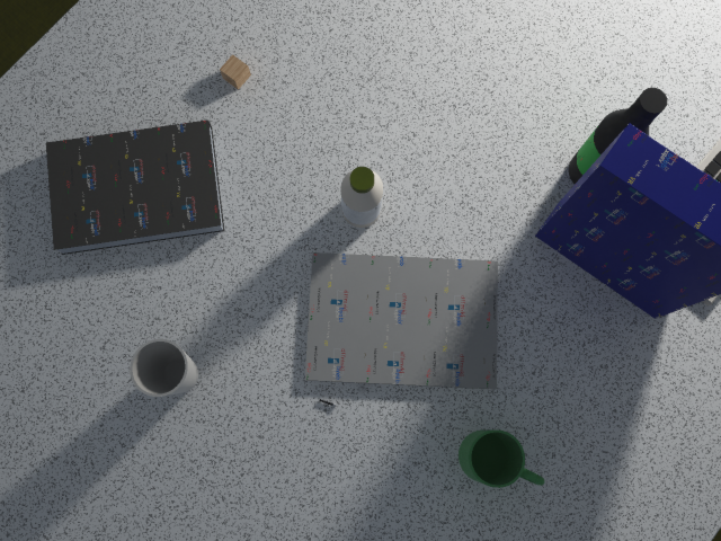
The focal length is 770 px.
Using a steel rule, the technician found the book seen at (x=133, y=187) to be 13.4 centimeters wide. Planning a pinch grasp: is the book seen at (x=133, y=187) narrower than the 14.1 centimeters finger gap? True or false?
true
